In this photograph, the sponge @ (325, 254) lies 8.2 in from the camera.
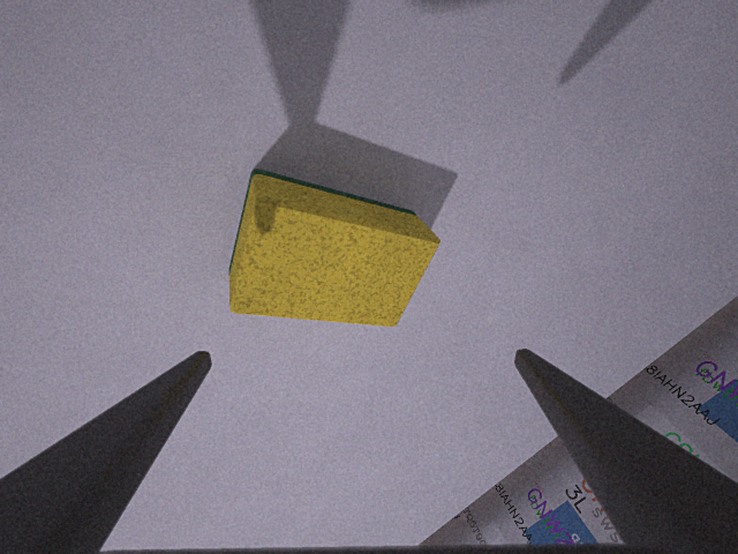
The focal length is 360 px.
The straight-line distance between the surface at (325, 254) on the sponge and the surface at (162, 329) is 5.5 in.
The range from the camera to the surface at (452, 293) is 13.1 in.
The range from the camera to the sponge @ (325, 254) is 8.2 in.
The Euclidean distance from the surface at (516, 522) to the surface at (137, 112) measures 35 in.
